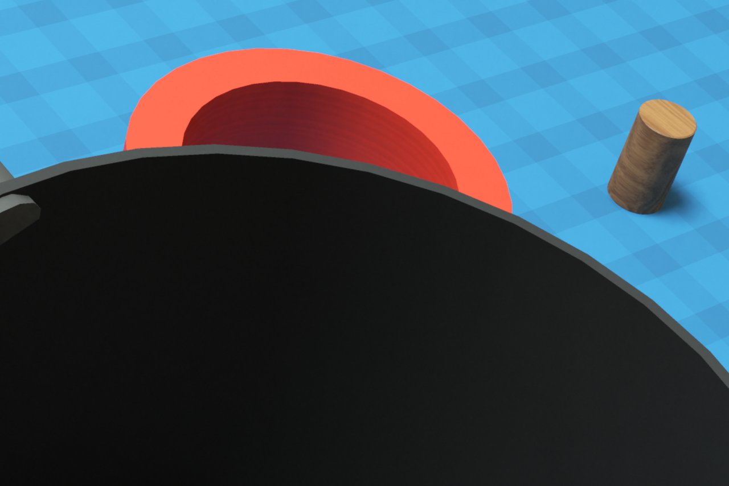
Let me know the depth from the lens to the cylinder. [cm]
Roughly 66.9 centimeters from the viewpoint.
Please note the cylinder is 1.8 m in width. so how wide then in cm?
It looks closer to 1.8 centimeters, so I'd double-check that 1.8 m.
